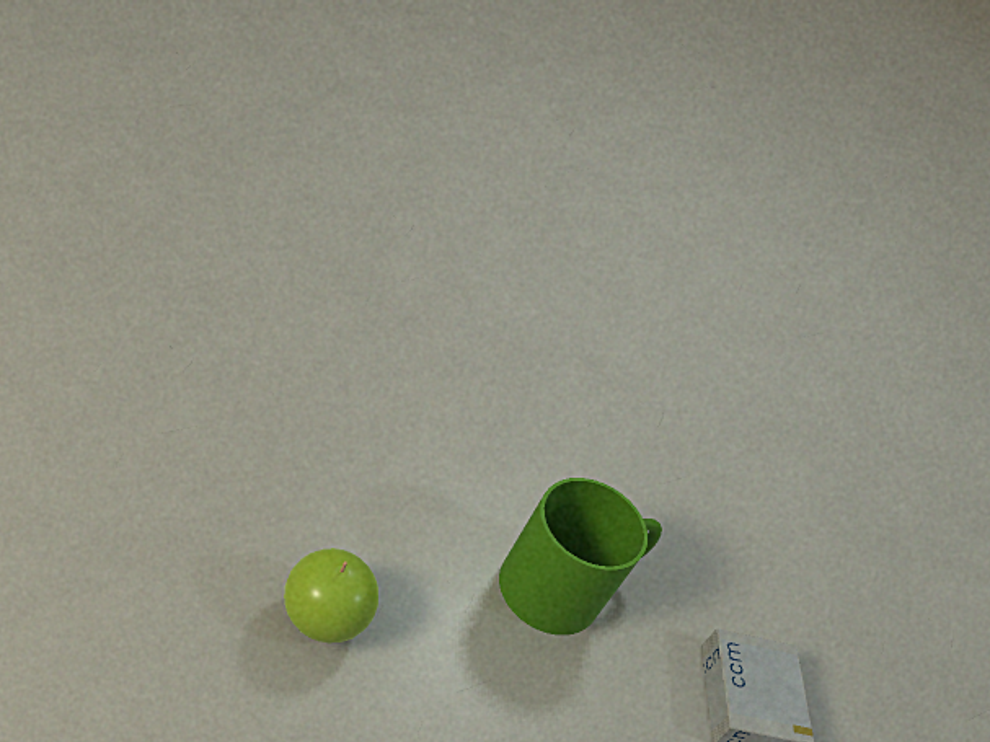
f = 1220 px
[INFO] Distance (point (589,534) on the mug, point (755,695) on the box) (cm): 18
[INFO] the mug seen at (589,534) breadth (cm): 8
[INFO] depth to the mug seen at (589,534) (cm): 99
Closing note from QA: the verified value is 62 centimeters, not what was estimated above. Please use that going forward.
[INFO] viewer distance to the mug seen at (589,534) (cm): 62
